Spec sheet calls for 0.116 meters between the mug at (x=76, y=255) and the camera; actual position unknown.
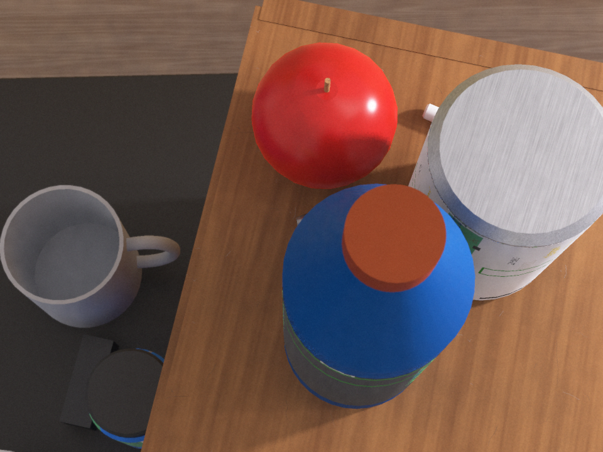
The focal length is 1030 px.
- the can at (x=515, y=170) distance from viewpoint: 0.387 meters
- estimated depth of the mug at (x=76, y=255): 0.84 meters
